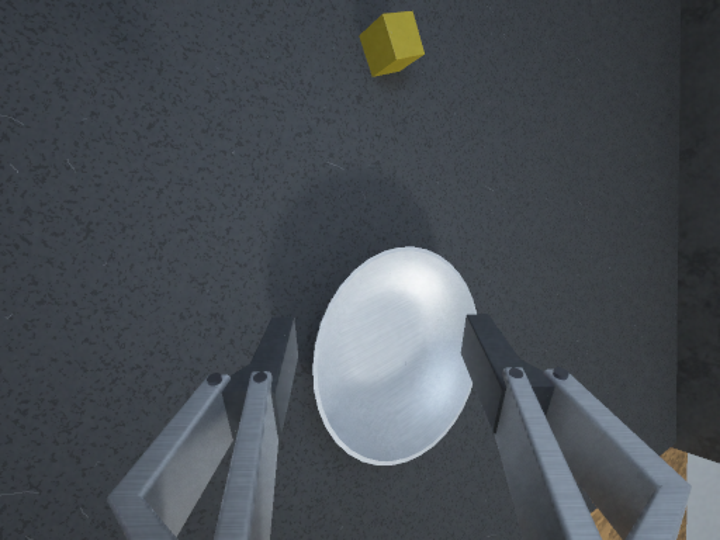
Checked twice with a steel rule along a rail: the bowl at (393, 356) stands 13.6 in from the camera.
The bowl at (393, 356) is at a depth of 13.6 in.
